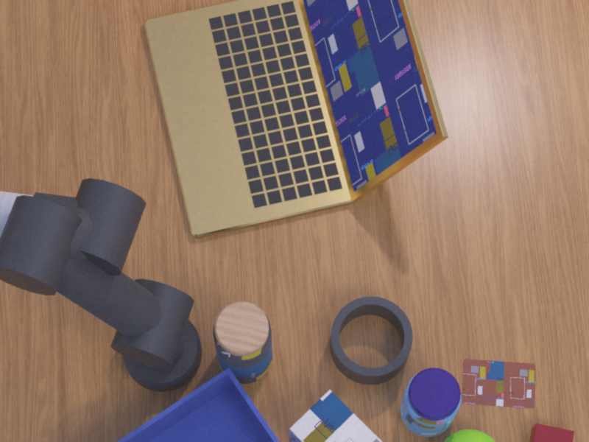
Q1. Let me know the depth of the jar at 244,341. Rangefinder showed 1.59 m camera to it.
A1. 1.59 m.

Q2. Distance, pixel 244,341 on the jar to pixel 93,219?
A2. 0.24 m.

